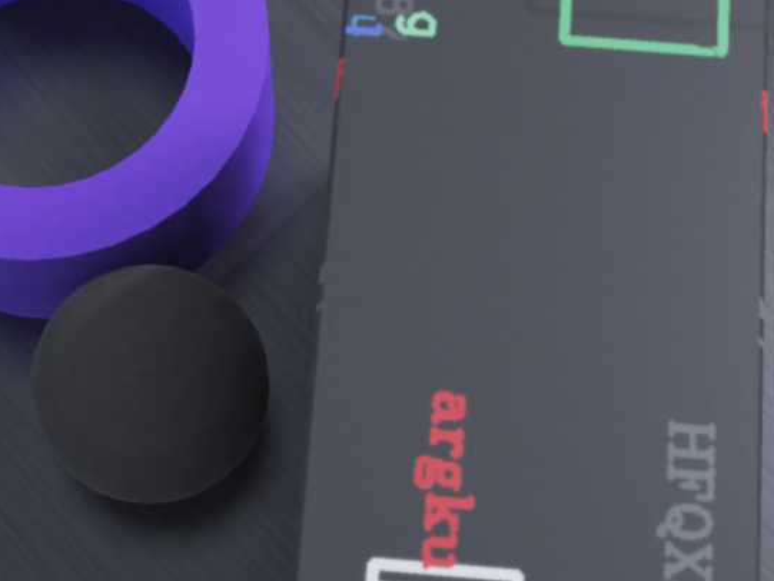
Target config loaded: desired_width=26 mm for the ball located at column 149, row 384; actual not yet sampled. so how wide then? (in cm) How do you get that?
Distance ≈ 41.5 cm
Opposite edges: (66, 468), (234, 300)
Span in the image = √((234 - 66)² + (468 - 300)²) = 238 px
Focal length ≈ 1790 px
True span = distance · span in the image / focal length = 41.5 · 238 / 1790 = 5.5 cm
